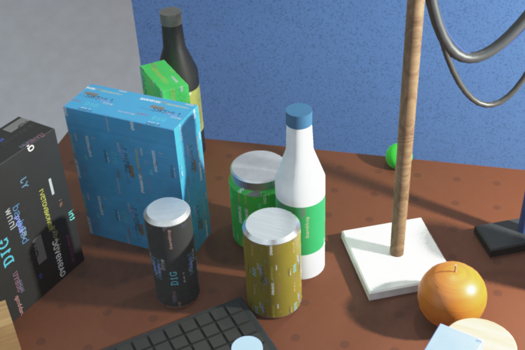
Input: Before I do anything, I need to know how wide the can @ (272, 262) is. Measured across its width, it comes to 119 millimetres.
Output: 119 millimetres
